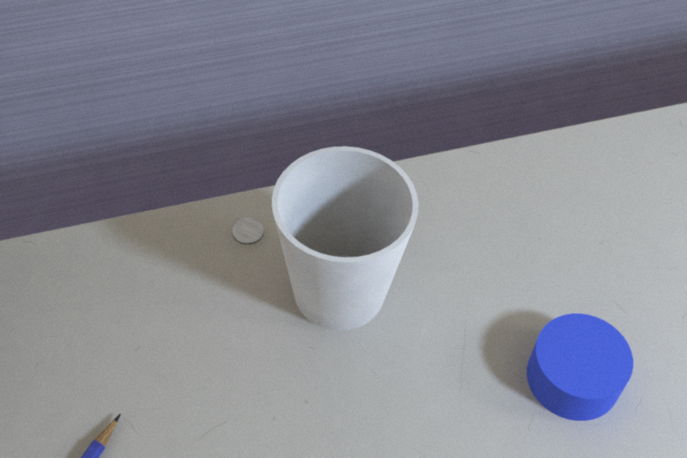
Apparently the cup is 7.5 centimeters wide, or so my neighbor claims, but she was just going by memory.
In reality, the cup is 7.1 centimeters wide.
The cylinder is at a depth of 51.6 centimeters.
